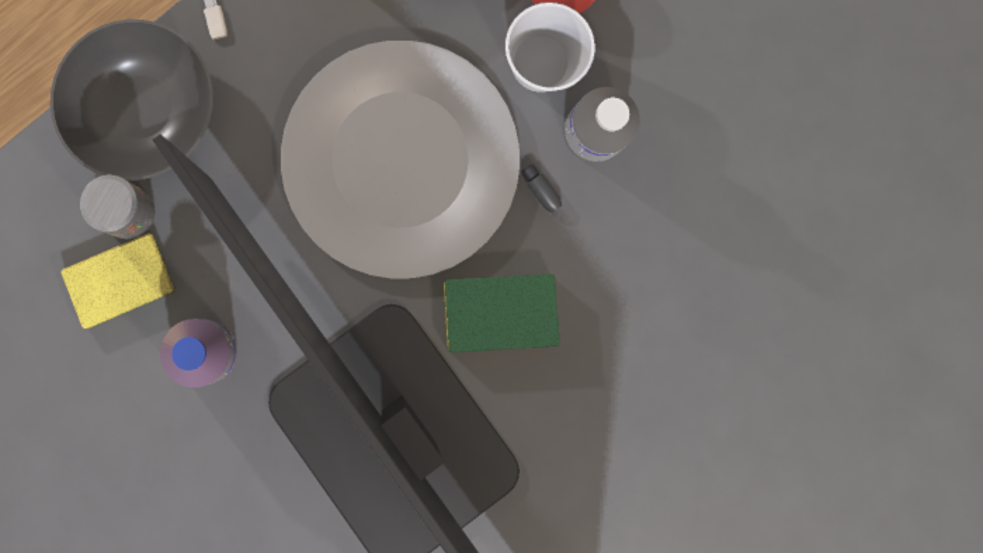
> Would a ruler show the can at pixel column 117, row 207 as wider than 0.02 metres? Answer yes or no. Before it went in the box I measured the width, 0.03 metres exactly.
yes
